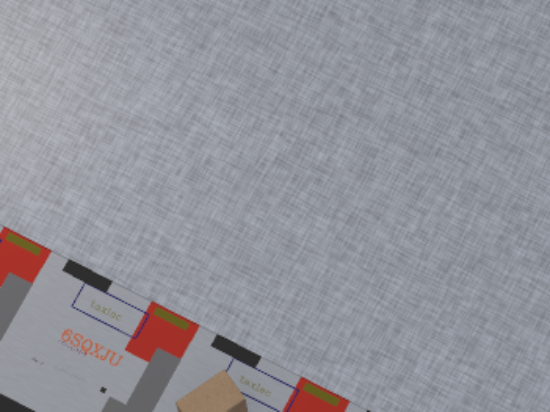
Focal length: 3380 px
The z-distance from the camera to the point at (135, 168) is 4.7 metres.
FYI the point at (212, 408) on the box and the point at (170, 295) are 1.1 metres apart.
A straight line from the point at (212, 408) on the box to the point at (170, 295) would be 1.1 metres long.
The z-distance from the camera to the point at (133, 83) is 4.8 metres.
